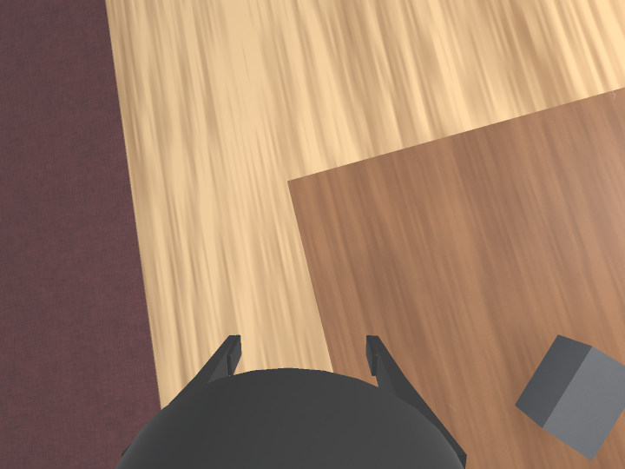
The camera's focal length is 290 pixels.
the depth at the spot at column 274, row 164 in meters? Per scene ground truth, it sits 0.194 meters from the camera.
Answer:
0.194
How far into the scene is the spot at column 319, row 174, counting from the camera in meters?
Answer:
0.189
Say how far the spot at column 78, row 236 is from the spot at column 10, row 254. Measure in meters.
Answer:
0.289
